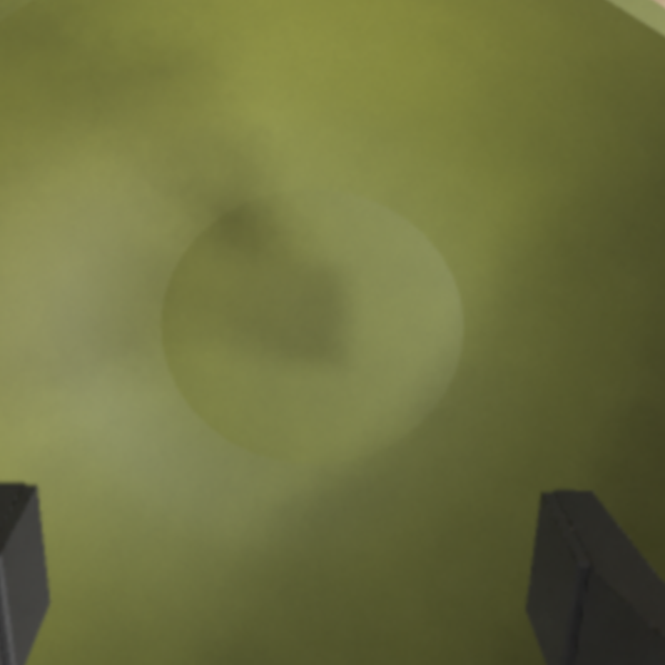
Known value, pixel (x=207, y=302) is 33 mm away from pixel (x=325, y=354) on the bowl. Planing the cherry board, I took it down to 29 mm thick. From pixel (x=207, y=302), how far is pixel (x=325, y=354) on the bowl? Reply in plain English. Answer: A straight line from pixel (x=325, y=354) on the bowl to pixel (x=207, y=302) would be 33 mm long.
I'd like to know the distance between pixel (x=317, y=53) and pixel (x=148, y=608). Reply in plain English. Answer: As the crow flies, pixel (x=317, y=53) to pixel (x=148, y=608) is 143 mm.
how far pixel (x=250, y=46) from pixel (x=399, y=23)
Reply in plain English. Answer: Straight-line distance, pixel (x=250, y=46) to pixel (x=399, y=23): 30 mm.
